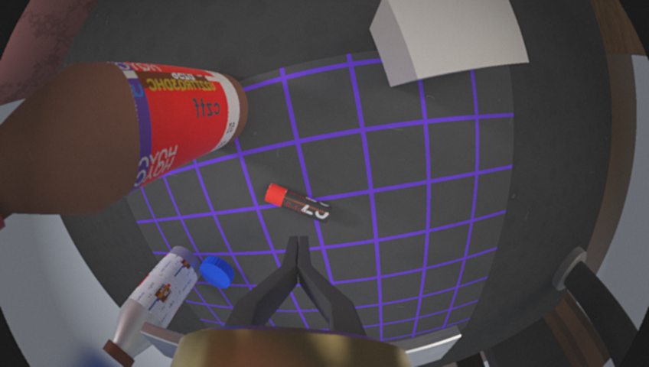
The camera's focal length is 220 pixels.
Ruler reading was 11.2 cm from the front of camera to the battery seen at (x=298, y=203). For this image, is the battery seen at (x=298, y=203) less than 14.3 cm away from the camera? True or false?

true

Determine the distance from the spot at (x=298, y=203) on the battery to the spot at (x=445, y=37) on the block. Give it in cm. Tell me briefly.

It comes to 10 cm.

